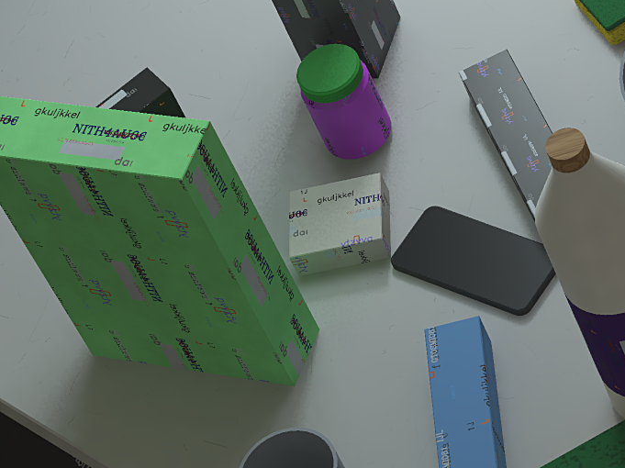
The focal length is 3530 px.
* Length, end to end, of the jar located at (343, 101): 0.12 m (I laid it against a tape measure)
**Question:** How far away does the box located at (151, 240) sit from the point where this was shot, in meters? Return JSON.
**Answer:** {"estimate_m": 3.25}

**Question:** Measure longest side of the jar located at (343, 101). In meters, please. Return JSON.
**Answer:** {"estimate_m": 0.12}

